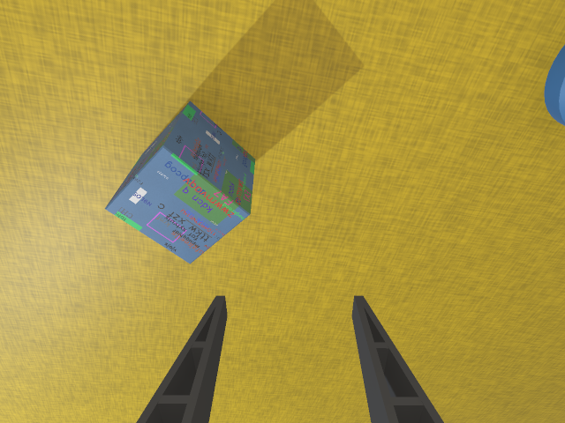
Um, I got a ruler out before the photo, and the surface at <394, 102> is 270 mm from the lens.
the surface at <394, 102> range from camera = 270 mm
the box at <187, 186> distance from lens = 216 mm
